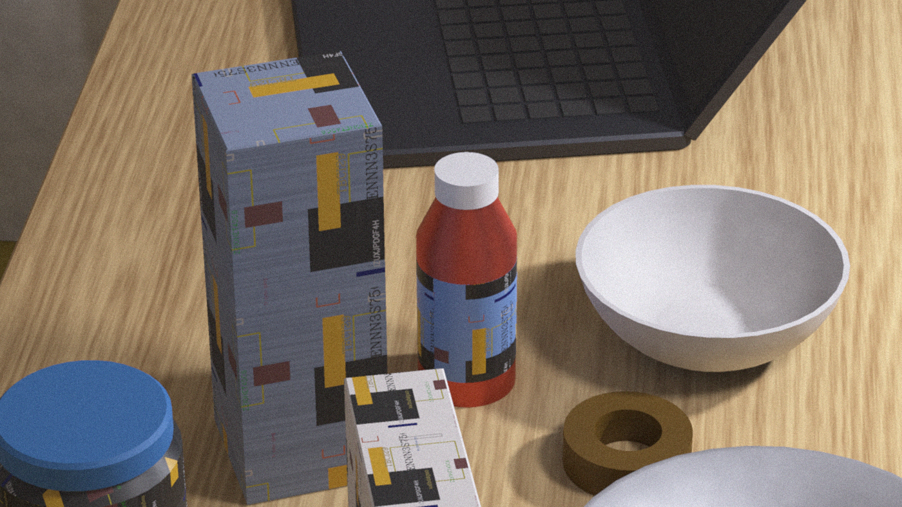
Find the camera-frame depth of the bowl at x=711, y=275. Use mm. 1401 mm.
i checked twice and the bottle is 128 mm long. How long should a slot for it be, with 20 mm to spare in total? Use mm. 148 mm.
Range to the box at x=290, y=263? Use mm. 1190 mm.
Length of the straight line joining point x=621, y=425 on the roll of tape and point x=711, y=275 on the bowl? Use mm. 138 mm.
